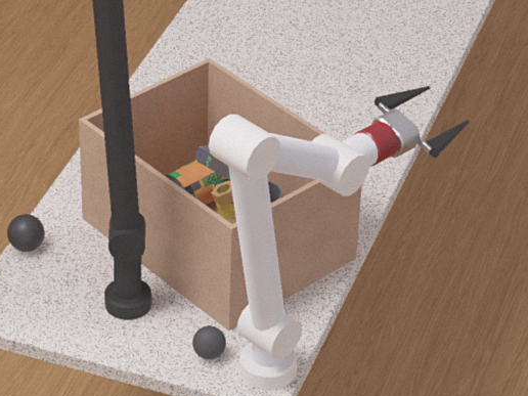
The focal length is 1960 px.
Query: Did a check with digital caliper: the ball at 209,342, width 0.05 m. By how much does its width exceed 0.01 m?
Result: 0.04 m.
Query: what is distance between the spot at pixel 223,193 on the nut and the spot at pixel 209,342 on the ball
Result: 0.25 m.
